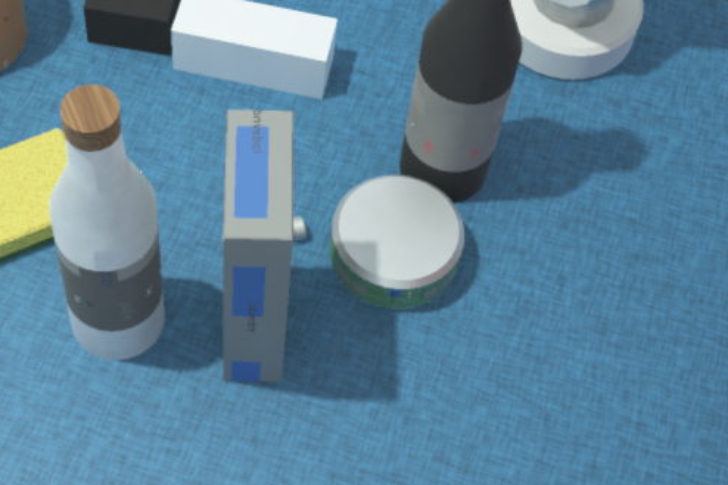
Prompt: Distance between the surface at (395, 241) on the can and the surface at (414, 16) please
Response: 8.5 in or so.

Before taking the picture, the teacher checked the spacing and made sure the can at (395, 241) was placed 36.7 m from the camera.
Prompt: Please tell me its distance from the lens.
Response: I think there's been a mix-up: it looks like 36.7 in, not 36.7 m.

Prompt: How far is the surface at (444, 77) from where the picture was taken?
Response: The surface at (444, 77) sits about 34.5 in away.

